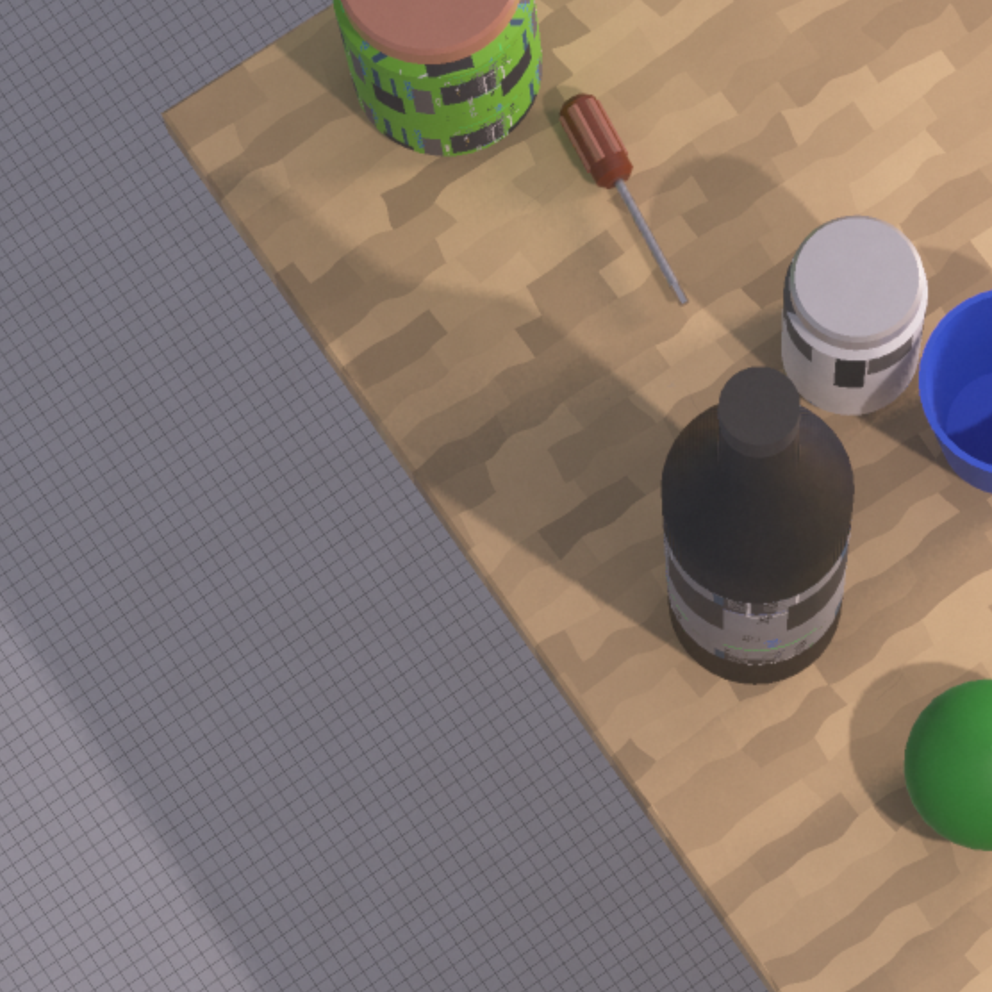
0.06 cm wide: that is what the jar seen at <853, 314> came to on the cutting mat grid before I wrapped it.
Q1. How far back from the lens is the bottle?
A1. Approximately 1.53 m

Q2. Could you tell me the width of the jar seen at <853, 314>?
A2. That 0.06 cm doesn't fit this picture. I'd estimate 0.06 m.

